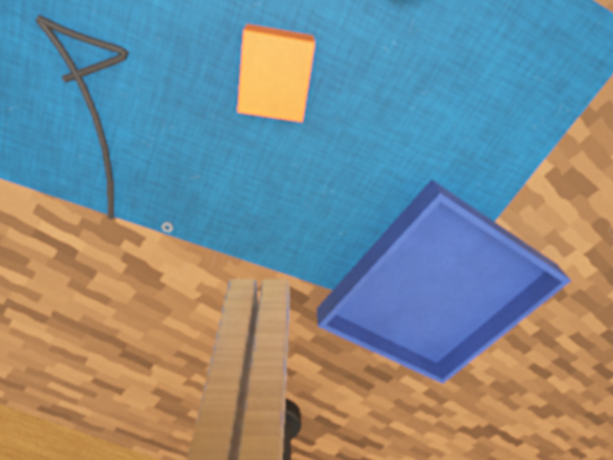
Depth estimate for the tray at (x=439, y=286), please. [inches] 19.4
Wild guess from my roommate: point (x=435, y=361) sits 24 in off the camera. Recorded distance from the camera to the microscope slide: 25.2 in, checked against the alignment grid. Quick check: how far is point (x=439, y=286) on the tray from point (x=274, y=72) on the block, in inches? 11.9
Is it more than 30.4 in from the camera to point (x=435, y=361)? Nope.
